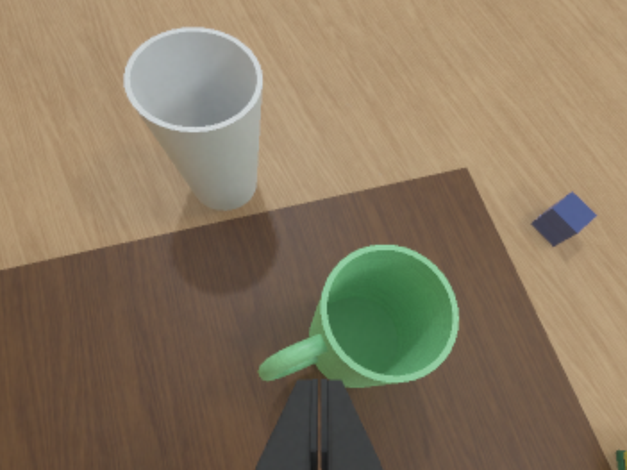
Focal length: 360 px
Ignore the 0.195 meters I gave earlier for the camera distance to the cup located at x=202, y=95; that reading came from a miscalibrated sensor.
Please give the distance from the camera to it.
The camera sees the cup located at x=202, y=95 at a depth of 0.265 meters.
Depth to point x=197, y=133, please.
Point x=197, y=133 sits 0.201 meters from the camera.
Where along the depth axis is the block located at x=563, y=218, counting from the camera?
The block located at x=563, y=218 has a depth from the camera of 0.288 meters.
